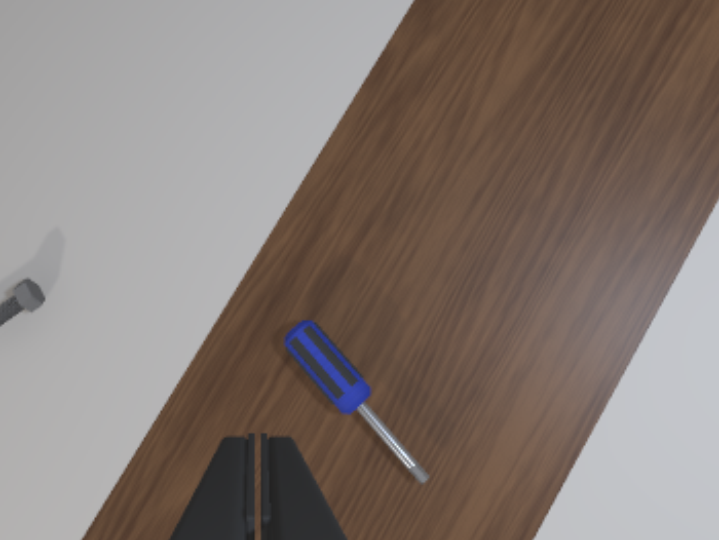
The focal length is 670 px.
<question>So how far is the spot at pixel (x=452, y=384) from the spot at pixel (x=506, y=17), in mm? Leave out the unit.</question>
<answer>228</answer>
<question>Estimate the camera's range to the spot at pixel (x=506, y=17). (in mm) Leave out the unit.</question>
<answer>424</answer>
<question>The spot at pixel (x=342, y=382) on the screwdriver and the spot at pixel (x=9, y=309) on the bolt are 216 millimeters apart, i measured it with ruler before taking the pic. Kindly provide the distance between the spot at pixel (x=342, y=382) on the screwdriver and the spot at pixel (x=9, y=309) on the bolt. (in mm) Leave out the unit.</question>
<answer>216</answer>
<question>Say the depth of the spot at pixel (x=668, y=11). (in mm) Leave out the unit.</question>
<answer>419</answer>
